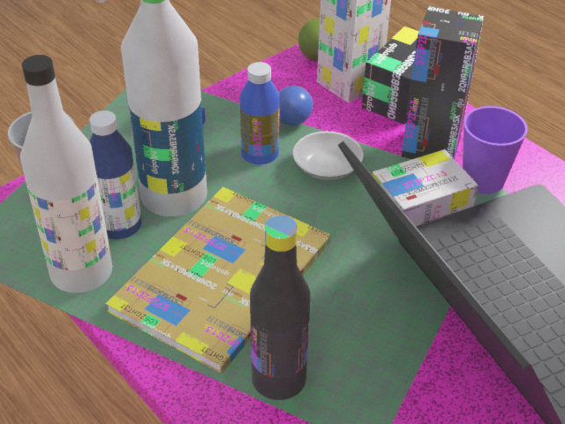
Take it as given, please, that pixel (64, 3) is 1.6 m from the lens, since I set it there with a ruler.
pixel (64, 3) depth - 1.6 m
